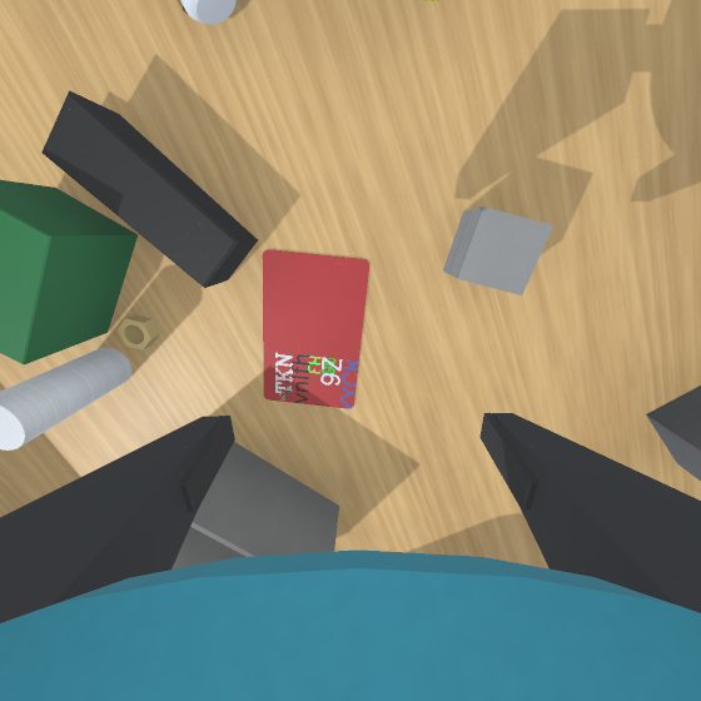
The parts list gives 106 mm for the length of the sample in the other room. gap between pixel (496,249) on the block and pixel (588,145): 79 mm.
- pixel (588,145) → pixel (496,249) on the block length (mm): 79
